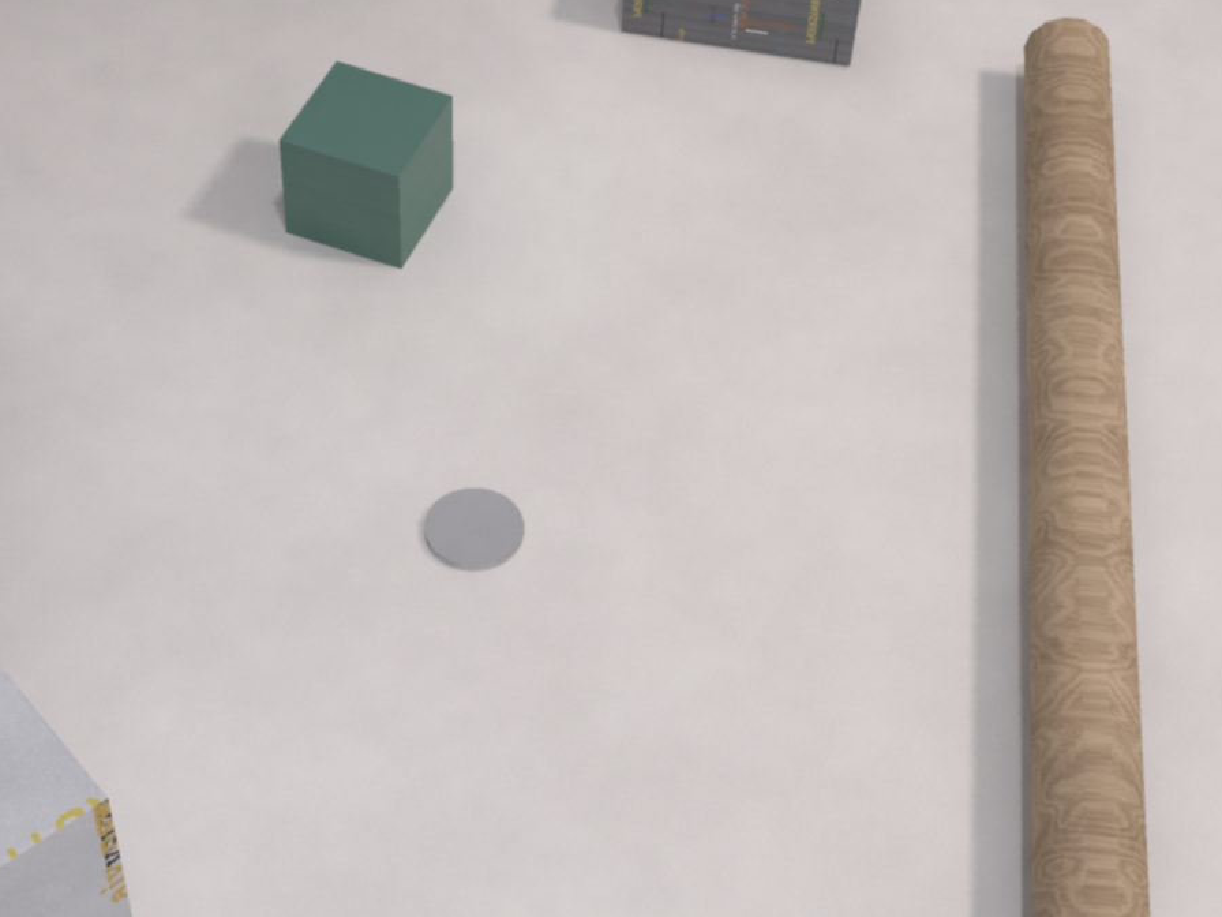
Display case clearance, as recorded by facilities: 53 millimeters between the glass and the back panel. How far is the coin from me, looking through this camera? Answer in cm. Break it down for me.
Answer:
Physical size ≈ 2.4 cm
Opposite edges: (424, 529), (524, 529)
Apparent size = 524 - 424 = 100 px
Focal length ≈ 2430 px
Depth = focal length · physical size / apparent size = 2430 · 2.4 / 100 = 58.3 cm
